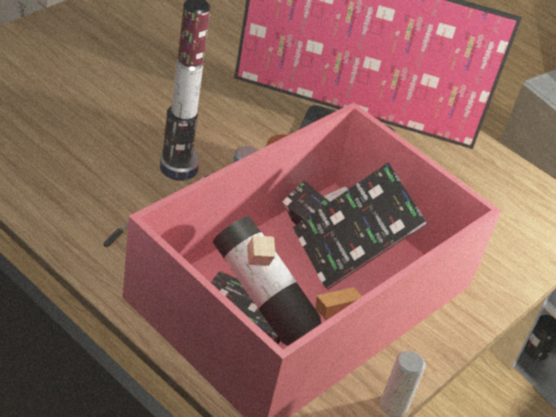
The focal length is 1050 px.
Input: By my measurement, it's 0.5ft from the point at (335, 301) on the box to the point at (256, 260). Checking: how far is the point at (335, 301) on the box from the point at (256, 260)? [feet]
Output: 0.5
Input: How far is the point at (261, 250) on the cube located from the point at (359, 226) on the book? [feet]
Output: 0.8
